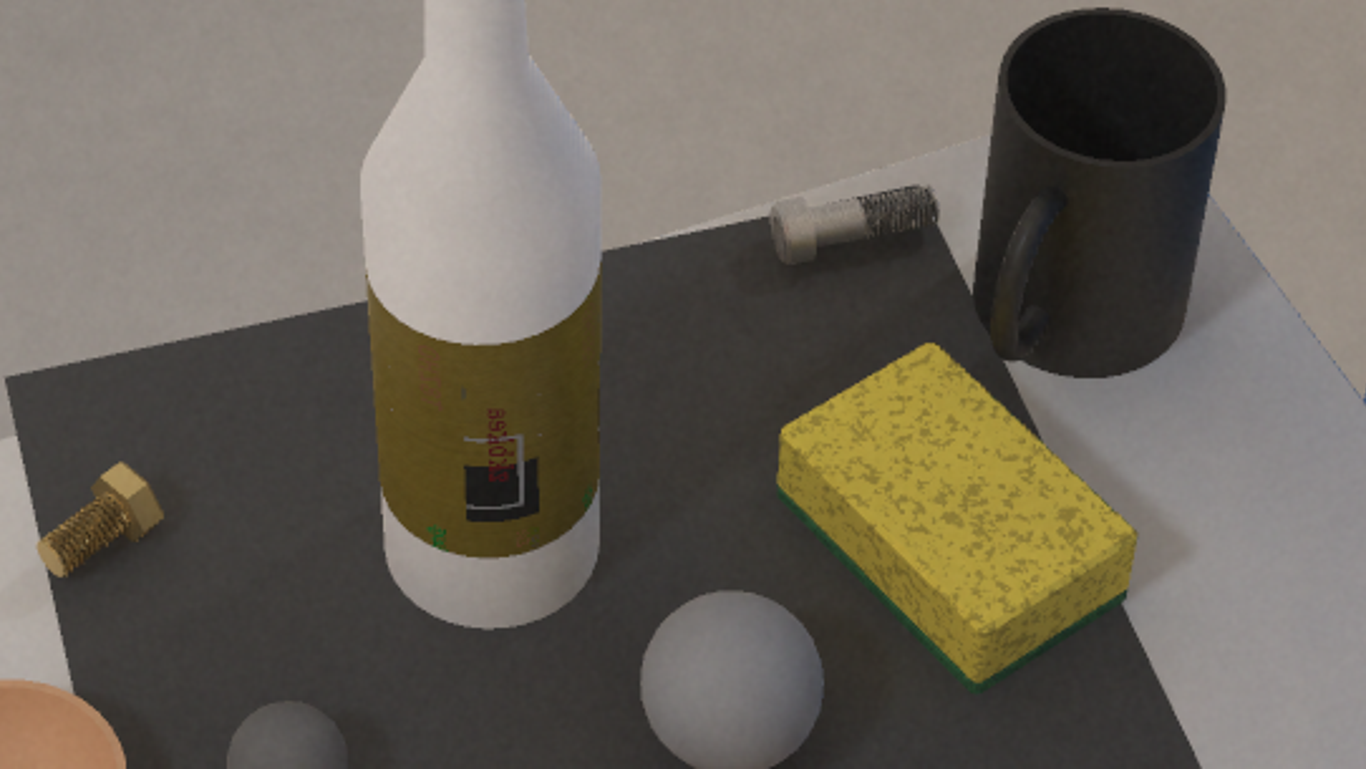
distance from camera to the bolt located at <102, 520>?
Looks like 121.2 cm.
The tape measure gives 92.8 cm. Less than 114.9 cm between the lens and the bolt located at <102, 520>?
Yep.
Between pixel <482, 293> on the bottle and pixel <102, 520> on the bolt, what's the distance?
Straight line: 16.1 cm.
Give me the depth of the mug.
Depth: 93.1 cm.
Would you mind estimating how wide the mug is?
6 cm wide.
